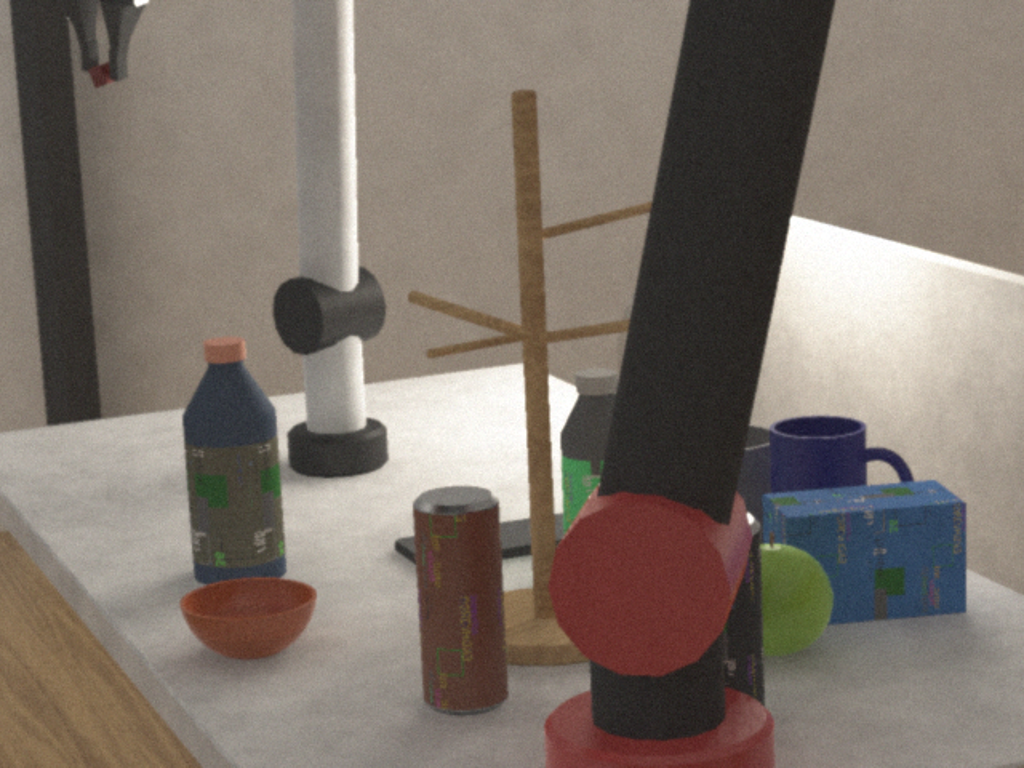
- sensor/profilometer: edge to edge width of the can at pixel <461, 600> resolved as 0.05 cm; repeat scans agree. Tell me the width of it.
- About 0.05 m, going by the photo. Is 0.05 cm a typo?
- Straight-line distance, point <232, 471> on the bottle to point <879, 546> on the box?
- 0.46 m
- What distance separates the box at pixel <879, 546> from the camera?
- 1.66 m
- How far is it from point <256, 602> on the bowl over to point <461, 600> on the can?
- 0.24 m
